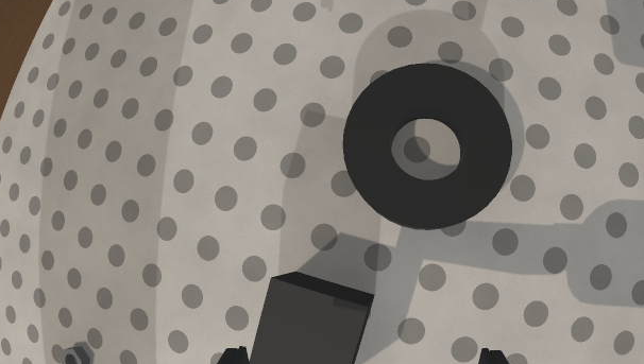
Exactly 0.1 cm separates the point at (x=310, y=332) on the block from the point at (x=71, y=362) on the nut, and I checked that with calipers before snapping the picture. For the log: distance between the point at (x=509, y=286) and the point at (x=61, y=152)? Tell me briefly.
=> Looks like 26.3 cm.
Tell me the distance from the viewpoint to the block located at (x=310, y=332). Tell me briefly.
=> 15 cm or so.
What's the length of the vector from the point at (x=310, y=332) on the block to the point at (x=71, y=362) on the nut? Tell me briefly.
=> 0.1 cm can't be right. It looks like about 16.5 cm.
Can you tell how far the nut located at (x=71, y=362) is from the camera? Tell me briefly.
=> Roughly 20.7 cm.
